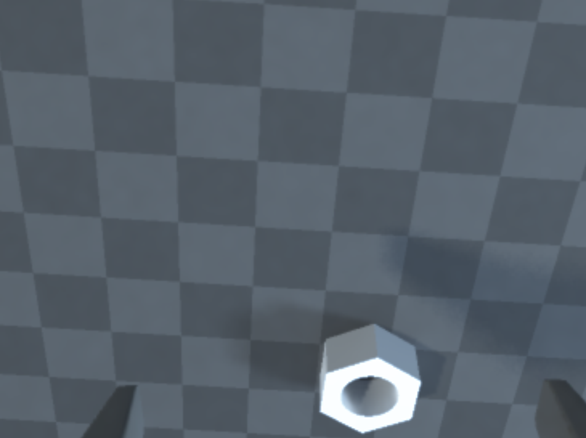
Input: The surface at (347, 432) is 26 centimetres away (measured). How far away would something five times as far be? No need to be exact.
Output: That comes to 130 centimetres.
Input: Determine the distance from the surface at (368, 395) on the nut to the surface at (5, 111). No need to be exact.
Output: It comes to 14 centimetres.
